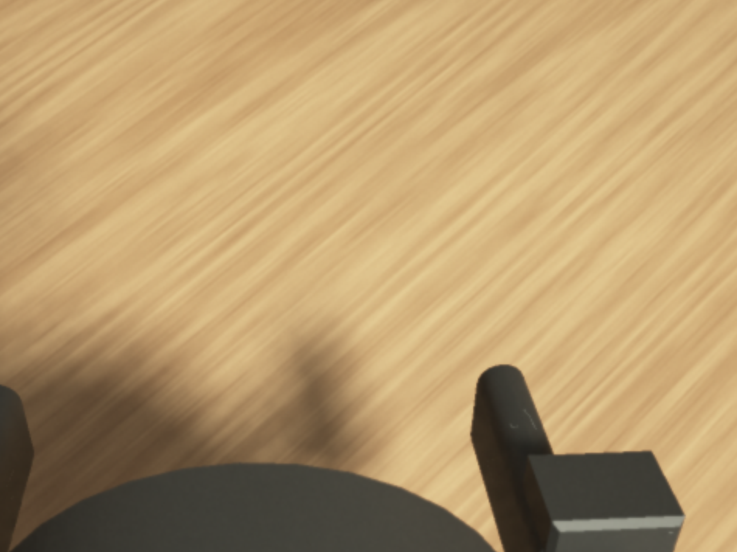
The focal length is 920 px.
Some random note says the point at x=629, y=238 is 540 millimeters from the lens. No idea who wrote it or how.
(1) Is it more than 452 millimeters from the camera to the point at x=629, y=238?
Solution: No.
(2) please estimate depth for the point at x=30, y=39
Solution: It's about 277 millimeters away.
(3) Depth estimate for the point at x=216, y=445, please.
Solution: 253 millimeters or so.
